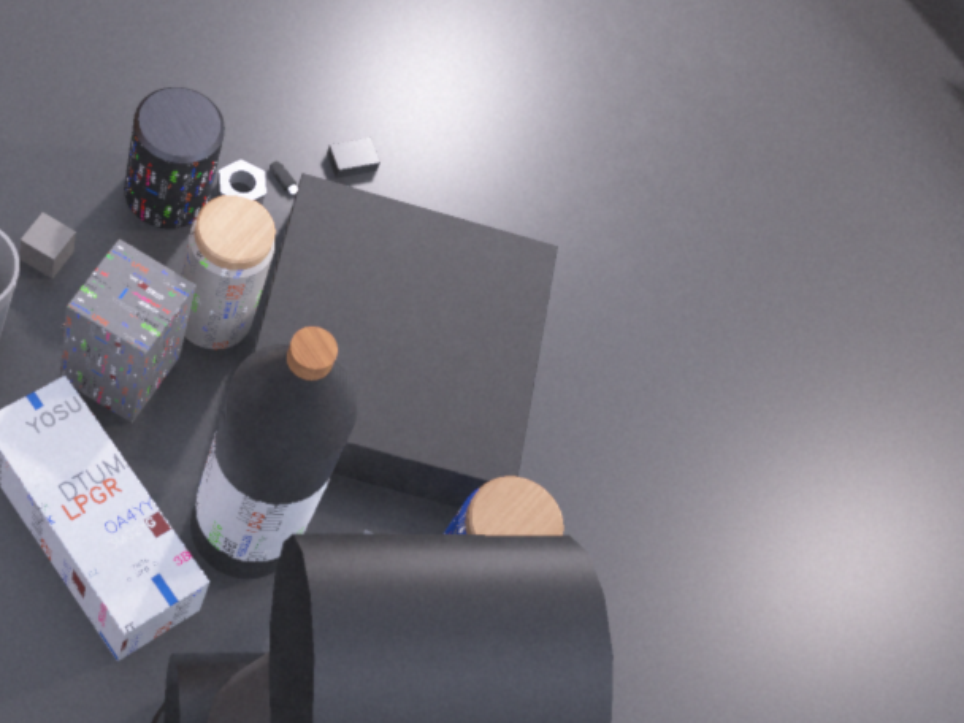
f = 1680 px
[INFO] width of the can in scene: 0.072 metres
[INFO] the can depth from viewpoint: 1.344 metres
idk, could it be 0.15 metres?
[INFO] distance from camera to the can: 1.344 metres
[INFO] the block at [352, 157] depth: 1.492 metres
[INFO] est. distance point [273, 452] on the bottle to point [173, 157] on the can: 0.339 metres
